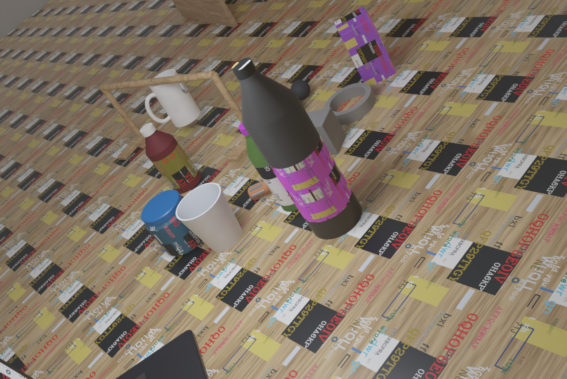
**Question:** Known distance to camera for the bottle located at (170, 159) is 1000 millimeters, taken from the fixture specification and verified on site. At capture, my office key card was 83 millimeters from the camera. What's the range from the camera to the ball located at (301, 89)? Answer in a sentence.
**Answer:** The camera is 1048 millimeters from the ball located at (301, 89).

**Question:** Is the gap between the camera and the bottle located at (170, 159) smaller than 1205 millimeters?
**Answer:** Yes.

